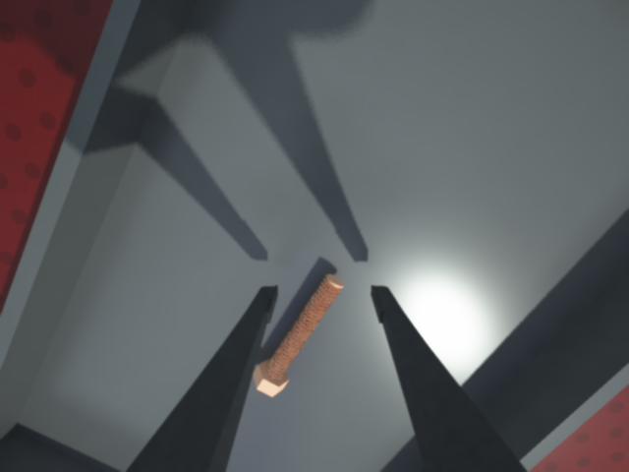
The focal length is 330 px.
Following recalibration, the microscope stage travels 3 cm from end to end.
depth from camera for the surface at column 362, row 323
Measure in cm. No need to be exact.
roughly 14 cm
